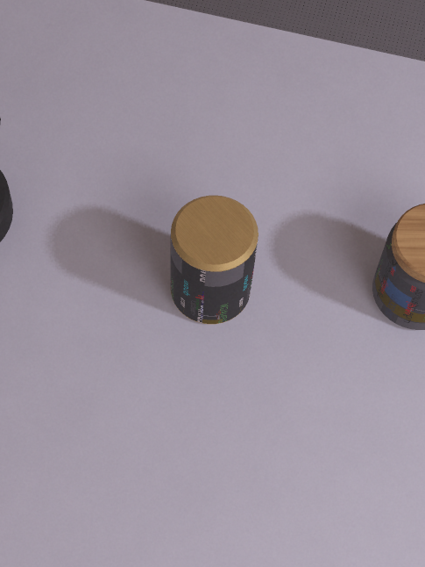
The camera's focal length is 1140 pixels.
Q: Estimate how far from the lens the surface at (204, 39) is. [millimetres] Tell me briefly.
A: Approximately 1191 millimeters.
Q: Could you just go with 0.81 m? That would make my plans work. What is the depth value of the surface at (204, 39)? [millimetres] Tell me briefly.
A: Its depth is about 1191 millimeters.
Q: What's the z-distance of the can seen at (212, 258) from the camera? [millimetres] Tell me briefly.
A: Close to 945 millimeters.
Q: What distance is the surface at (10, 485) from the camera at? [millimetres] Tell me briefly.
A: I'd say 962 millimeters.
